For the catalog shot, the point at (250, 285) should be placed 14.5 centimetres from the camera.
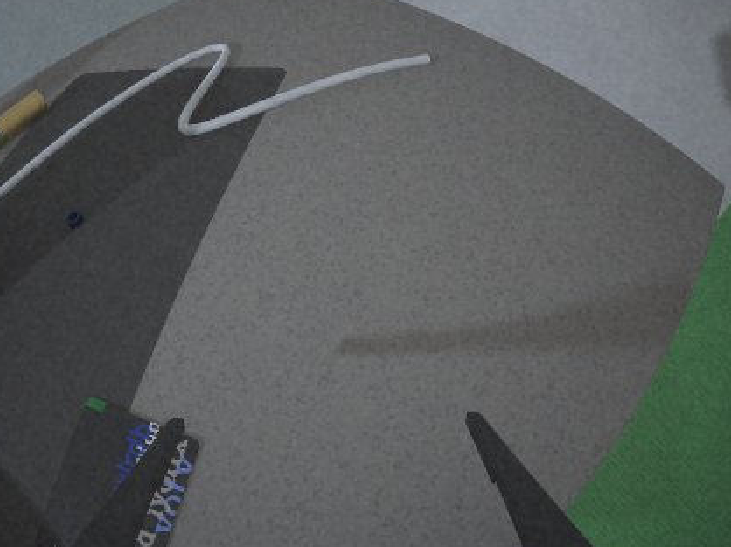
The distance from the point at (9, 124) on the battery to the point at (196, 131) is 17.3 centimetres.
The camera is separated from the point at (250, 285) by 17.3 centimetres.
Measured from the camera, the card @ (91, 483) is 12.3 centimetres away.
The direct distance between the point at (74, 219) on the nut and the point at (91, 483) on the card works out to 14.2 centimetres.
